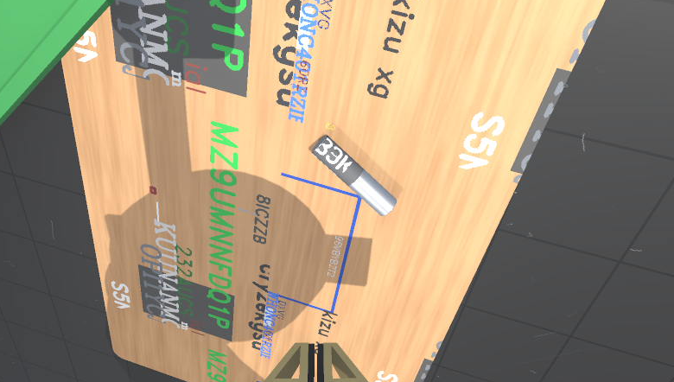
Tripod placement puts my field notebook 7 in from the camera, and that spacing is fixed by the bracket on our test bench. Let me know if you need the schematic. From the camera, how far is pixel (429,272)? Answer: About 10 in from the camera.
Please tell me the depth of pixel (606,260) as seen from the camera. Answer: Looks like 9 in.
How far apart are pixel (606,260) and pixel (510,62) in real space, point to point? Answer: Around 4 in.
